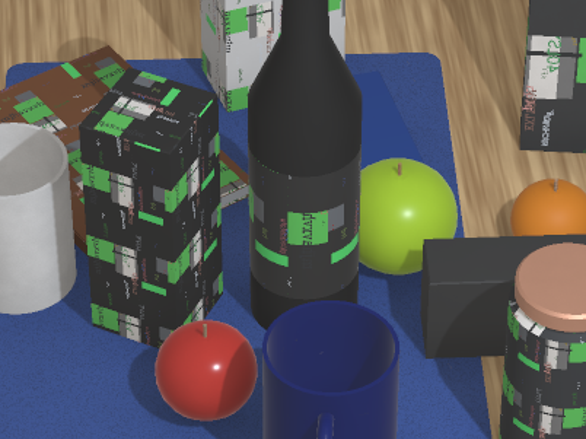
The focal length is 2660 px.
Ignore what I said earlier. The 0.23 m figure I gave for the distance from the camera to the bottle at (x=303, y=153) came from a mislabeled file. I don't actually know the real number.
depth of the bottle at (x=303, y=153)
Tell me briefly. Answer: 1.74 m or so.
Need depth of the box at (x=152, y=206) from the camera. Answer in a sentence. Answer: I'd estimate 1.76 m.
